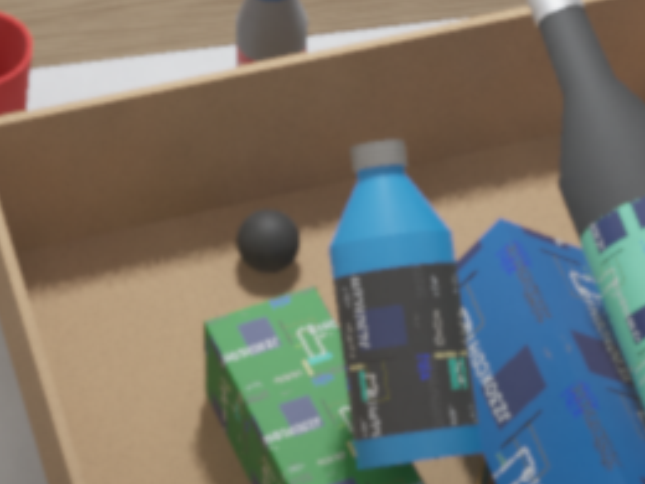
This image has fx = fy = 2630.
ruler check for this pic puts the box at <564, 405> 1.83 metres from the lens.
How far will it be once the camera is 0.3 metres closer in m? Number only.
1.53
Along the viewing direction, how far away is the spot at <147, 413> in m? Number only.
1.97
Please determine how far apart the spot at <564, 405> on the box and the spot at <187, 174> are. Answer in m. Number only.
0.39
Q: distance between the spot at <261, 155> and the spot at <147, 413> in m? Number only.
0.24
